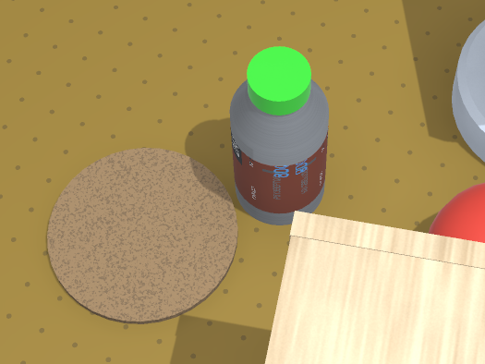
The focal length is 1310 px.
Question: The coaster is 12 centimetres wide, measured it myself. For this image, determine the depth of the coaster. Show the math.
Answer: Actual size = 12.0 cm (as stated)
Edge pixels: (48, 247), (236, 224)
Size in the image = √((236 - 48)² + (247 - 224)²) = 189 px
Distance from the camera = focal length × actual size / size in the image = 1310 × 12.0 / 189 = 83.2 cm
